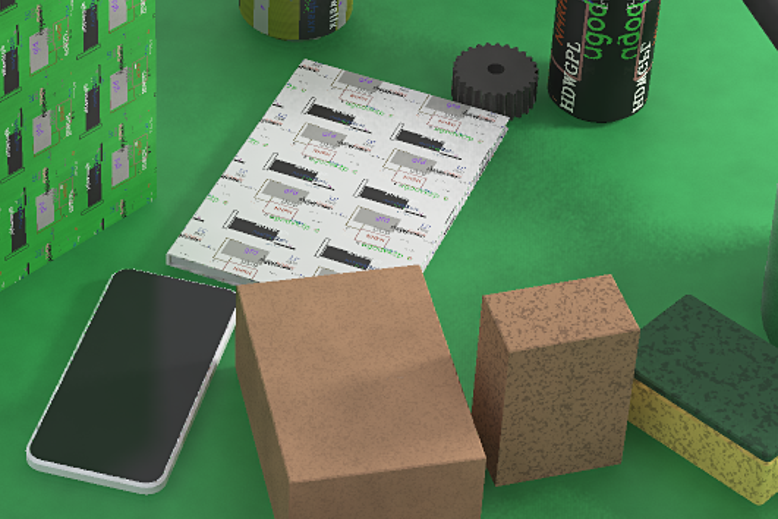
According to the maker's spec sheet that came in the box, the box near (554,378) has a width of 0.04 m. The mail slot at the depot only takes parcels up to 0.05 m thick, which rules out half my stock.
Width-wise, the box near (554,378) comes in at 0.04 m.
